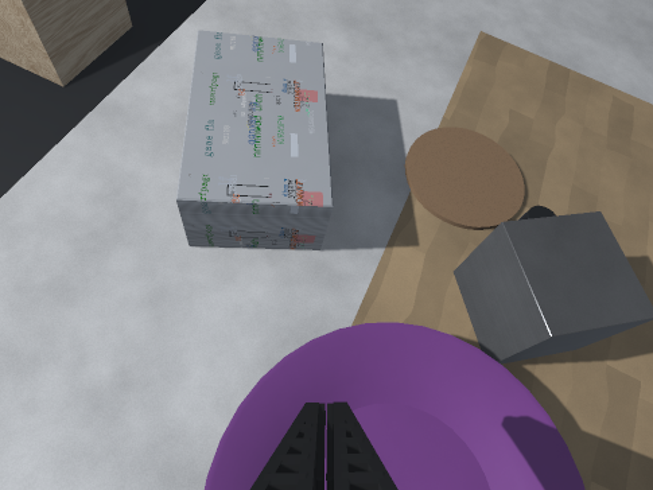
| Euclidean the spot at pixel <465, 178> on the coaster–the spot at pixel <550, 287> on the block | 126 mm |
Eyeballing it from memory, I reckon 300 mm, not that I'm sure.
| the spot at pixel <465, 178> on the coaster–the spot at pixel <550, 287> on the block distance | 126 mm |
